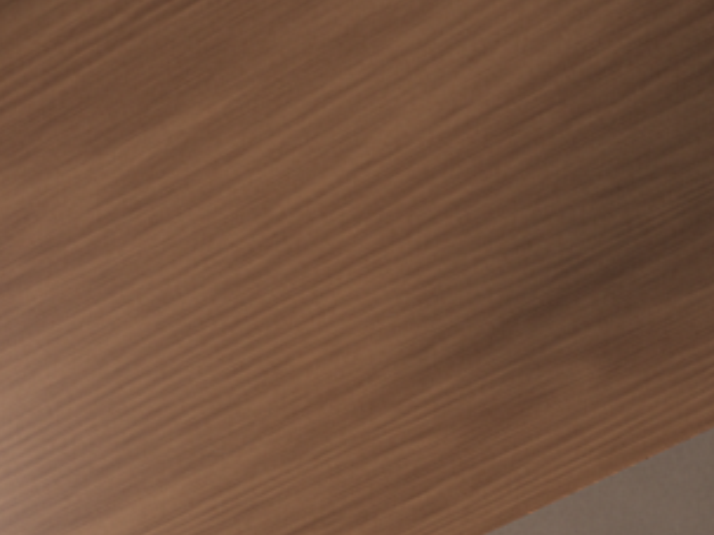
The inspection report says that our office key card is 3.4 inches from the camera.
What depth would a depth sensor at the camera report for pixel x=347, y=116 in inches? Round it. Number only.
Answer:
6
